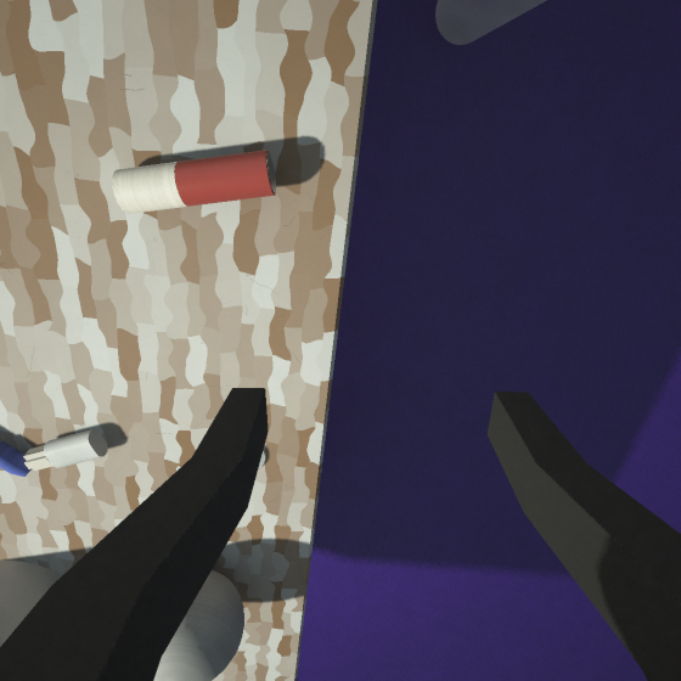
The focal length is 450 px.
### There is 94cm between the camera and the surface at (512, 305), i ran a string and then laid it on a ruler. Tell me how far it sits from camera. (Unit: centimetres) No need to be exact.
That's given as 94cm.

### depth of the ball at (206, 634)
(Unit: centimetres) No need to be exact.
That's 26cm.

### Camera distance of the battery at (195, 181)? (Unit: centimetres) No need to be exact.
18cm from the camera.

